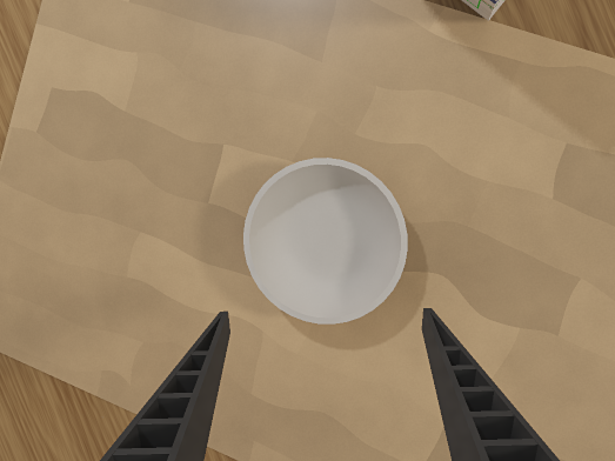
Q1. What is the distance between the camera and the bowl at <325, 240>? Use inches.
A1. ~10.2 inches

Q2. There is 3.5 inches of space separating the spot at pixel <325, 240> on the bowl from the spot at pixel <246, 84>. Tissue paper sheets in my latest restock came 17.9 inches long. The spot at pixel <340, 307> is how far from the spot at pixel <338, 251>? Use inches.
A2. ~1.1 inches

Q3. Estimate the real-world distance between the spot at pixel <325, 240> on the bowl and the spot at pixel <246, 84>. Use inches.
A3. 3.5 inches

